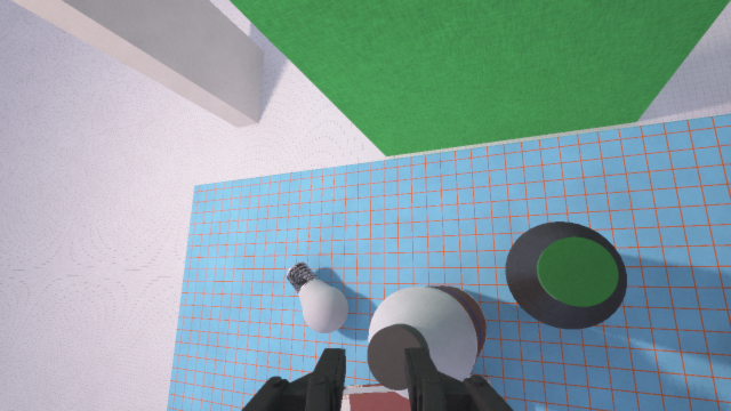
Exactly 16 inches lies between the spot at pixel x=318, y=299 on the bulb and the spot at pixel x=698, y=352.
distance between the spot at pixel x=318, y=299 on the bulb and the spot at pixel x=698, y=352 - 16 inches.
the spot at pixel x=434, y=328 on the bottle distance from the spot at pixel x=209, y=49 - 83.4 inches.
